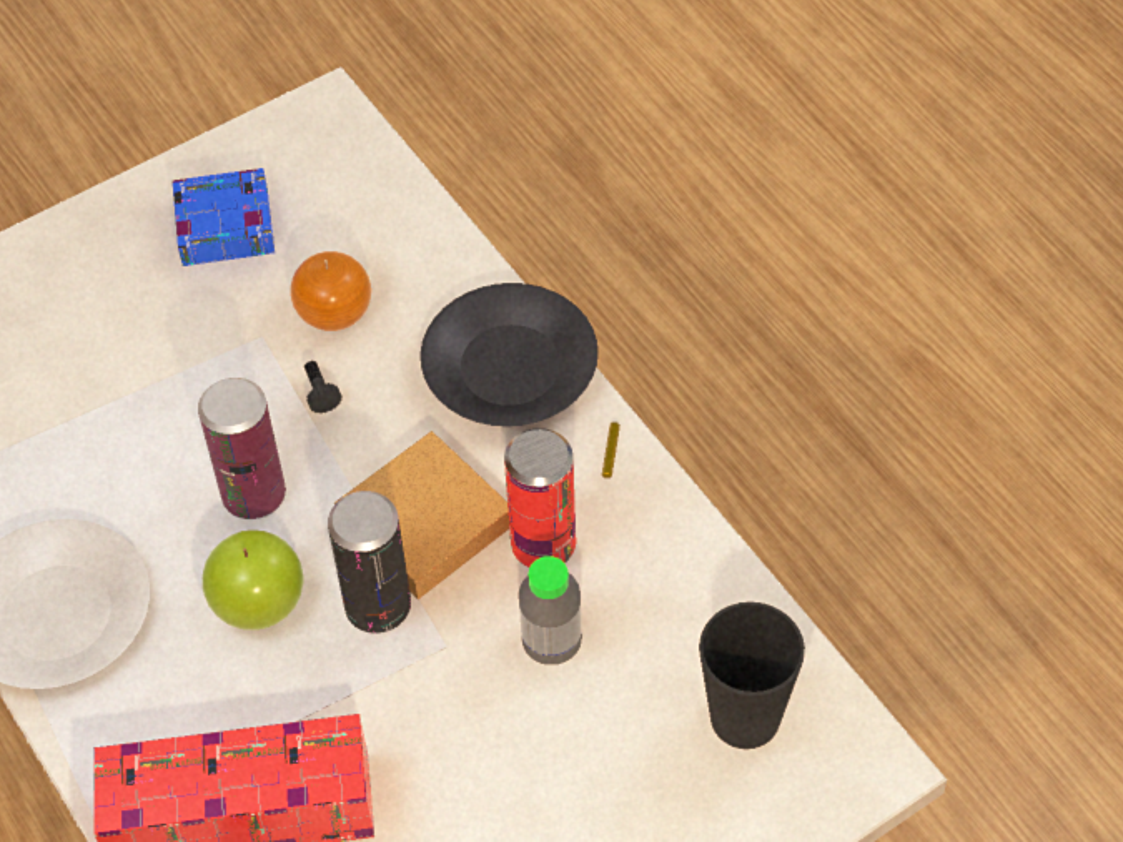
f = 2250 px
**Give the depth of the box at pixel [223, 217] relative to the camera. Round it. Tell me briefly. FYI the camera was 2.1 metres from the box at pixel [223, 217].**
That's given as 2.1 metres.

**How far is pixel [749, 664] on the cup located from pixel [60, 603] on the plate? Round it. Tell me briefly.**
Straight line: 0.6 metres.

